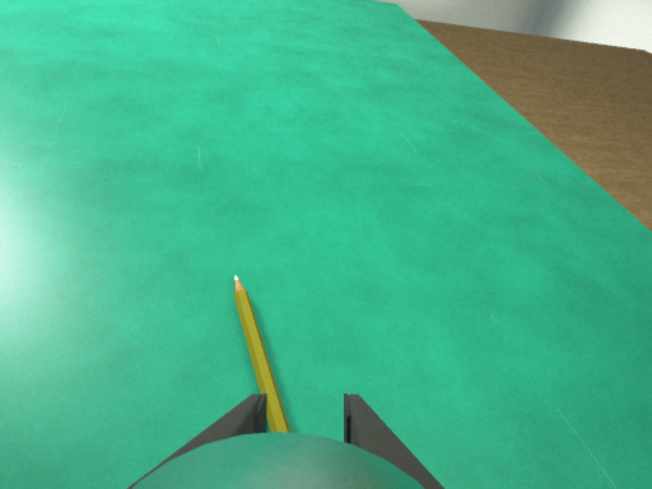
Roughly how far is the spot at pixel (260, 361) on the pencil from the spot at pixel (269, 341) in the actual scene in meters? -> 0.017 m
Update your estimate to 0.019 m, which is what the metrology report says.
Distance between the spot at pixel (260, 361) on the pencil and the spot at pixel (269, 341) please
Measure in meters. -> 0.019 m
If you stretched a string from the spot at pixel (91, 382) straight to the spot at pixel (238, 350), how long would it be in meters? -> 0.067 m
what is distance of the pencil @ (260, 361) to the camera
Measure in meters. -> 0.204 m
